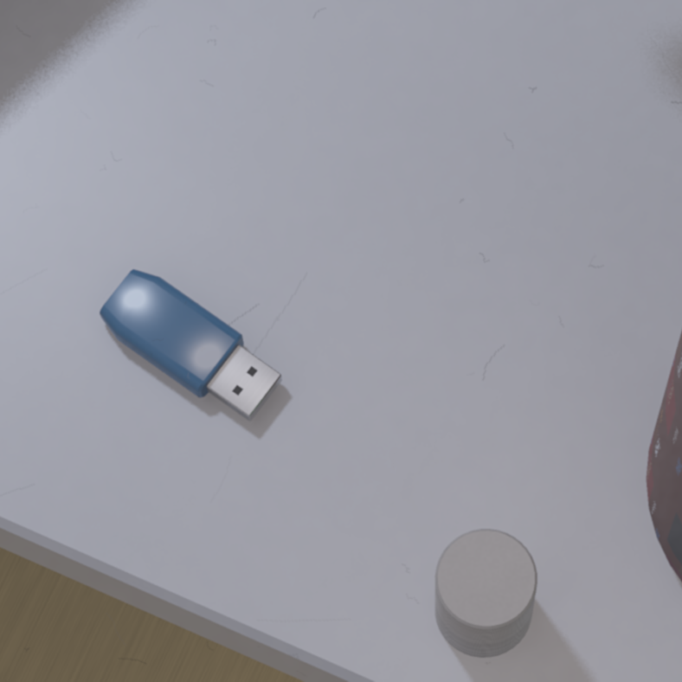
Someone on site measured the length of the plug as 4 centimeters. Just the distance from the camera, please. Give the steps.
Actual size = 4.0 cm (your figure)
Opposite edges: (114, 290), (267, 399)
Size in the image = √((267 − 114)² + (399 − 290)²) = 188 px
Focal length ≈ 3000 px
Distance from the camera = focal length × actual size ÷ size in the image = 3000 × 4.0 ÷ 188 = 63.8 cm
